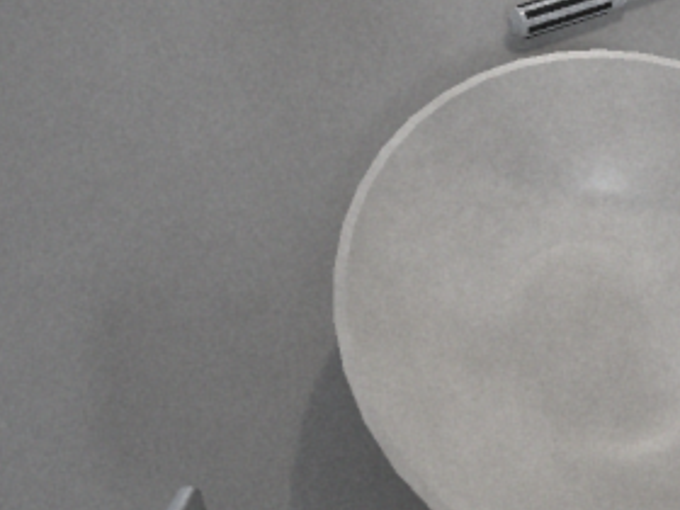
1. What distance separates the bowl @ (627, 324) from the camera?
Around 18.6cm
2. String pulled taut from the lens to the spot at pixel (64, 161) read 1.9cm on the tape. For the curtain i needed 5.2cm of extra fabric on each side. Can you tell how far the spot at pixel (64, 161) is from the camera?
That 1.9cm doesn't fit this picture. I'd estimate 25.7cm.
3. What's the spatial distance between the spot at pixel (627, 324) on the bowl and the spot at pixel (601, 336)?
Around 1cm
